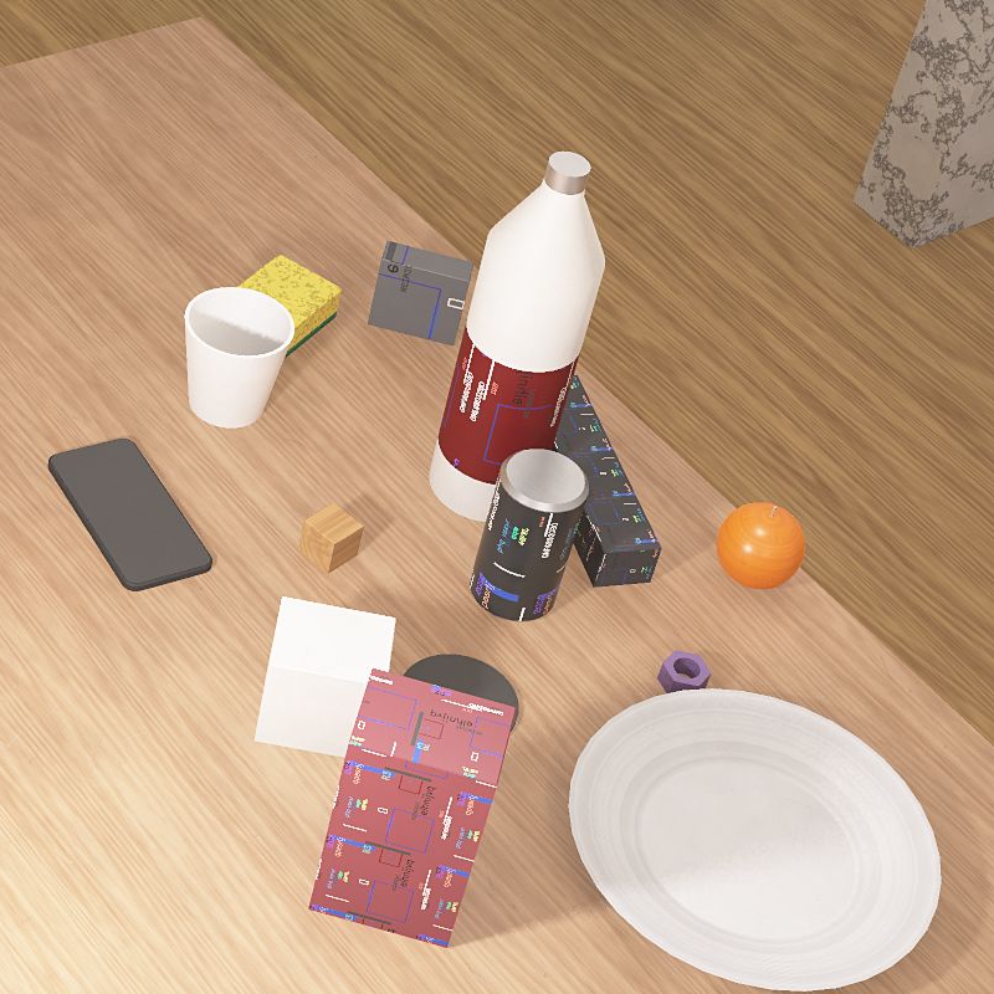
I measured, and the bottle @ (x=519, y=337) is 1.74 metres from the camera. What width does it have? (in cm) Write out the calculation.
Distance from the camera = 174.0 cm, as given
Edges: (466, 321), (579, 350)
Size in pixels = sqrt((579 - 466)^2 + (350 - 321)^2) = 117 px
Focal length: about 2500 px
True size = distance from the camera * size in pixels / focal length = 174.0 * 117 / 2500 = 8.1 cm
